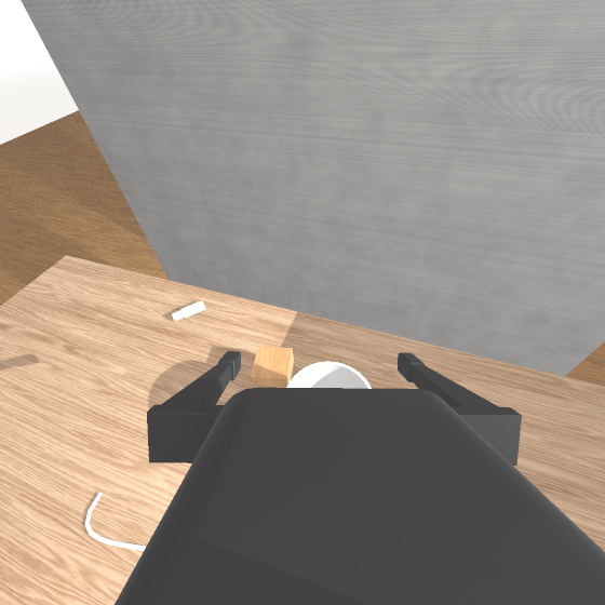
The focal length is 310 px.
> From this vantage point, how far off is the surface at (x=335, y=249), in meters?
0.625
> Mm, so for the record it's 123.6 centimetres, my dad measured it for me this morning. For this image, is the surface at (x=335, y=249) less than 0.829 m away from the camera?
No.
